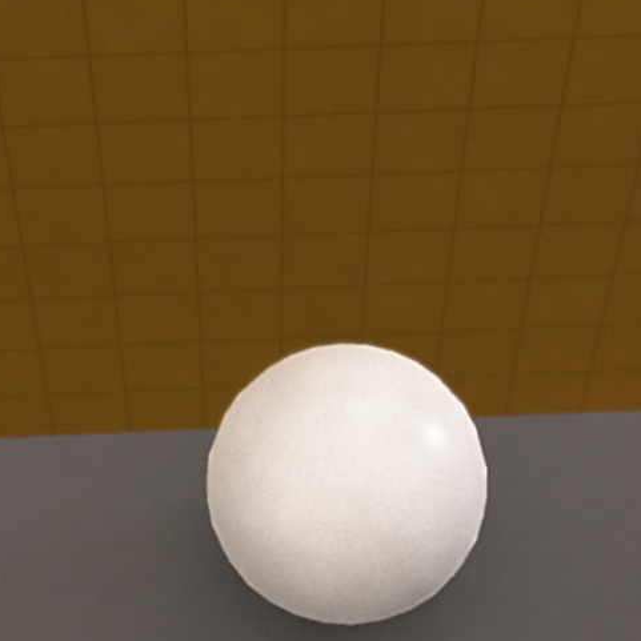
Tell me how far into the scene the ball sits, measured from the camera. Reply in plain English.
Estimated at 388 millimeters.
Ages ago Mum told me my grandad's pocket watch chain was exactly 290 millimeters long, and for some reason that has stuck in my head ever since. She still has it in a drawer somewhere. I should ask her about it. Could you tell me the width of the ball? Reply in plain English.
About 59 millimeters across.
